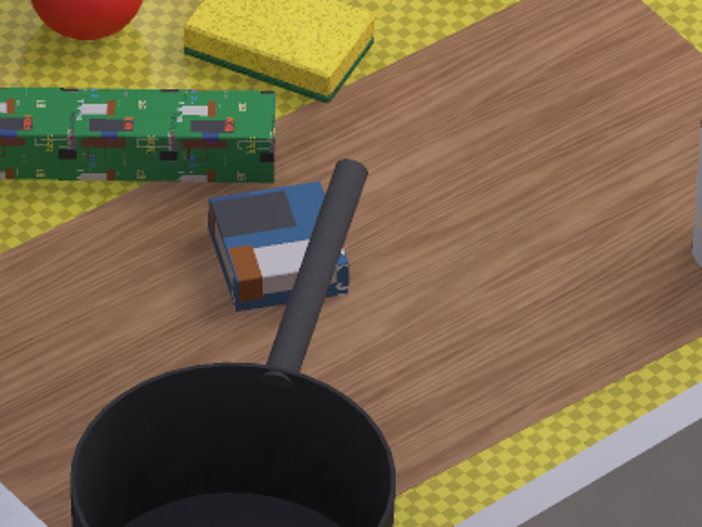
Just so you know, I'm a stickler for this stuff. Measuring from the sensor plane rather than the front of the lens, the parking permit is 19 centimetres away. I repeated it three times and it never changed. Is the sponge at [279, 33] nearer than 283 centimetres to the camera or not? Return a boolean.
False
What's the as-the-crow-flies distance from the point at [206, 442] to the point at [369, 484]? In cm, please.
11 centimetres.
